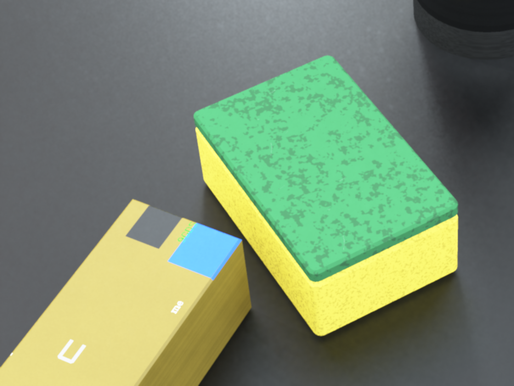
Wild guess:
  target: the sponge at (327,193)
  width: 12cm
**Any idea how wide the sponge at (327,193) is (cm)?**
7

